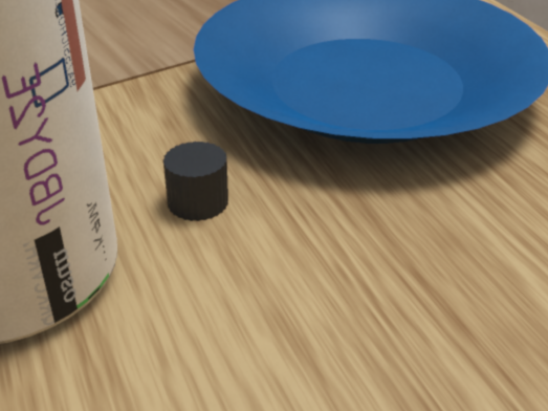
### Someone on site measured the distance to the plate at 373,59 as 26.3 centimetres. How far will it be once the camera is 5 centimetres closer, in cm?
21.3 centimetres.

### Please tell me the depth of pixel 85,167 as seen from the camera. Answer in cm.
15.2 centimetres.

